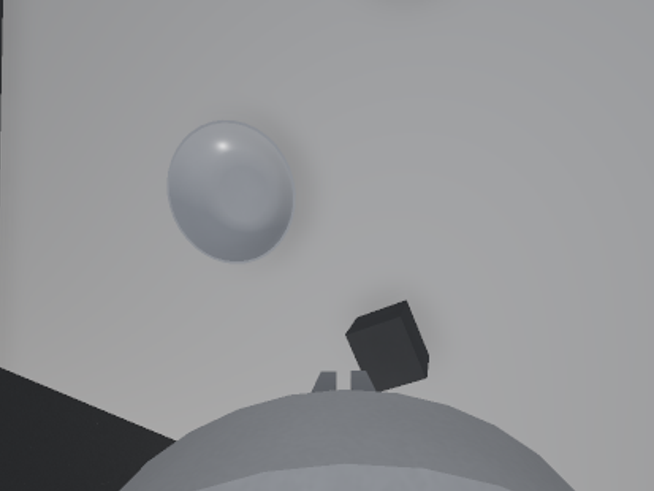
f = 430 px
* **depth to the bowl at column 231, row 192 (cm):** 54.4
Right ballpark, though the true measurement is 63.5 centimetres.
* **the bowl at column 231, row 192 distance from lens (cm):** 63.5
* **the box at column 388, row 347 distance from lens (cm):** 52.8
